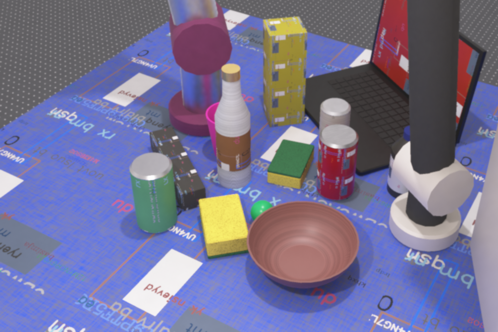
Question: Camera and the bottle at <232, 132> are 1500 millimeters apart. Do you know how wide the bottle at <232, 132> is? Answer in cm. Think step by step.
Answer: Distance ≈ 150.0 cm (as stated)
Edge pixels: (214, 126), (249, 125)
Apparent size = √((249 − 214)² + (126 − 125)²) = 35 px
Focal length ≈ 700 px
Actual size = distance × apparent size ÷ focal length = 150.0 × 35 ÷ 700 = 7.5 cm
